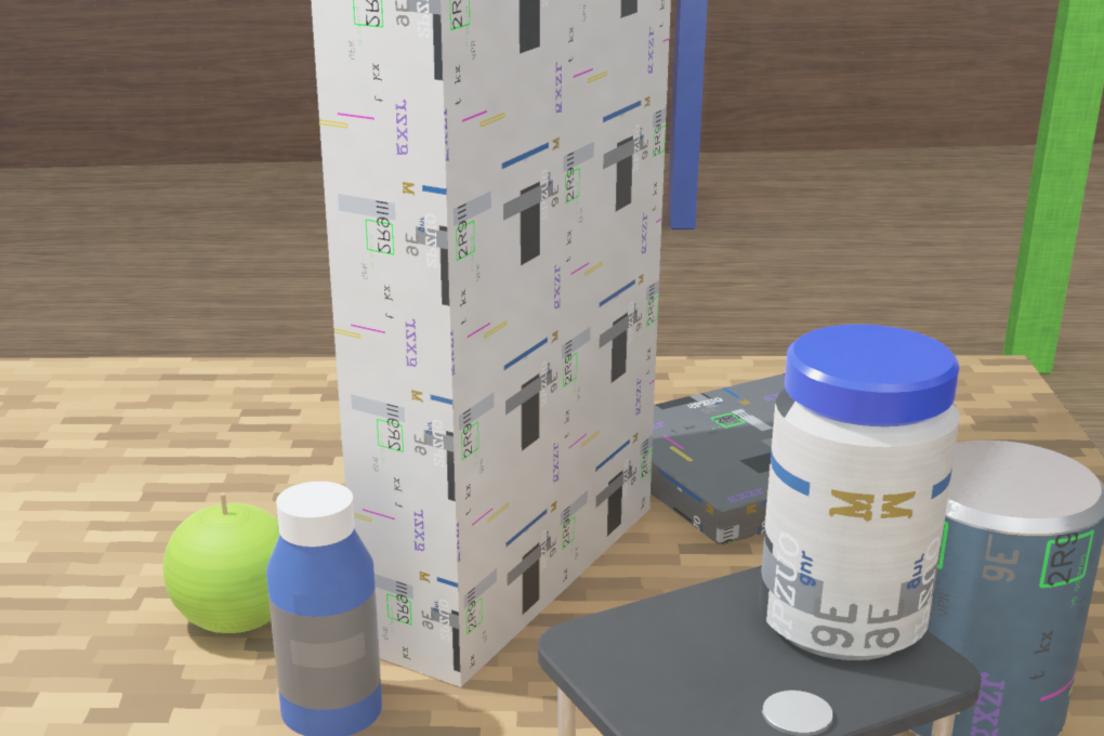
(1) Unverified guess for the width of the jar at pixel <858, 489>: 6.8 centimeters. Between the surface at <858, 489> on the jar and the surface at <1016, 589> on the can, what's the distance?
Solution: roughly 10.8 centimeters
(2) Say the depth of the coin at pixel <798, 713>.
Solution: roughly 47.7 centimeters
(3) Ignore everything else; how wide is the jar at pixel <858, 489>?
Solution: roughly 5.9 centimeters
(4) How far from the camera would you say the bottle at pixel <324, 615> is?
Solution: roughly 57 centimeters
